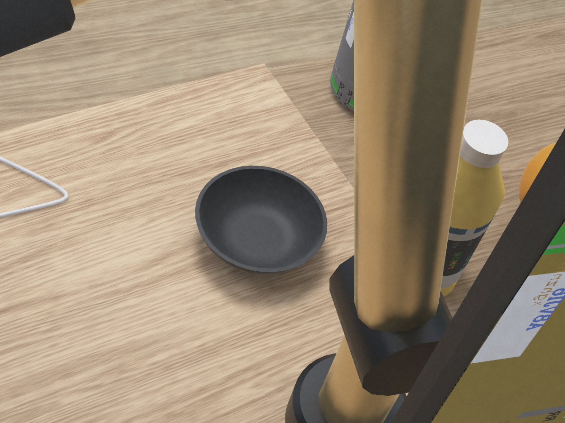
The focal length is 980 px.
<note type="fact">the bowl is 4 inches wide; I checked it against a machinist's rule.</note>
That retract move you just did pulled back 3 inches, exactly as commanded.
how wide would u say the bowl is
4 inches
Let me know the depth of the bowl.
approximately 31 inches
